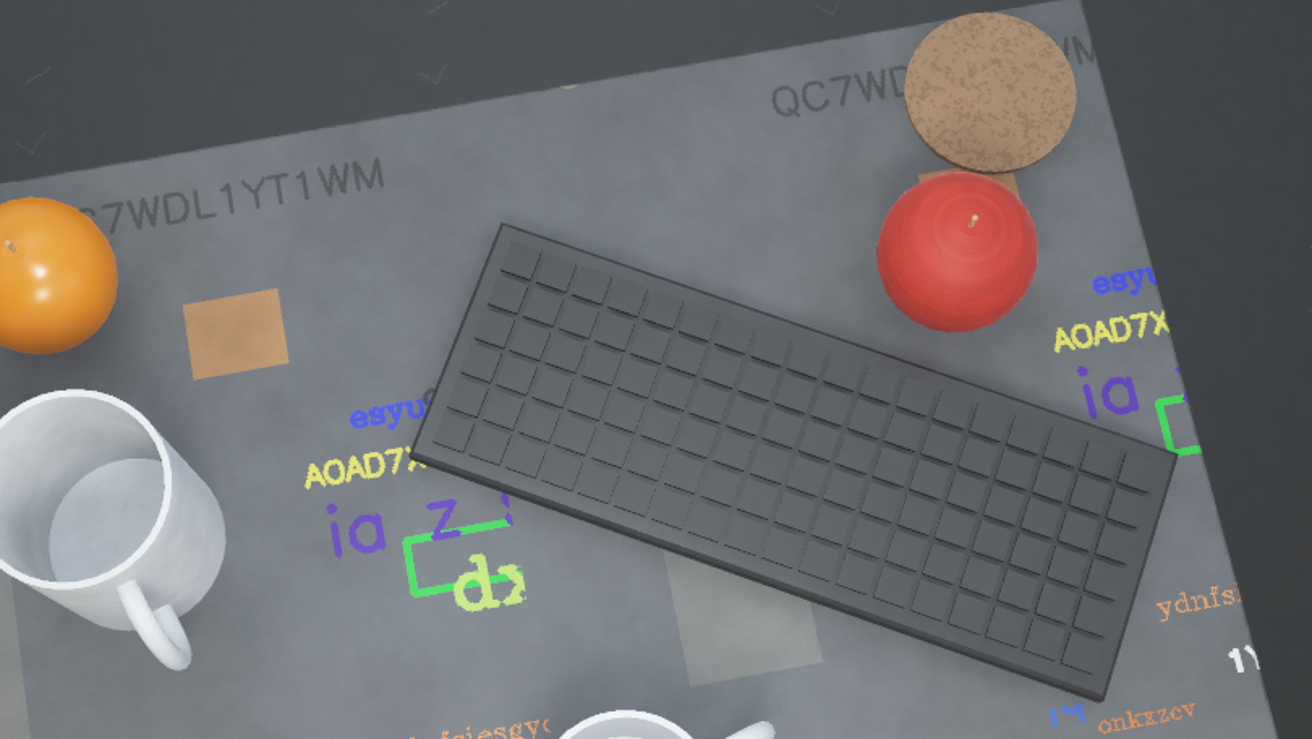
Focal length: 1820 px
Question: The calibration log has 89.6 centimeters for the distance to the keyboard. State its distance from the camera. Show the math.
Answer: Distance ~ 89.6 cm (from the question)
Answer: 89.6 cm
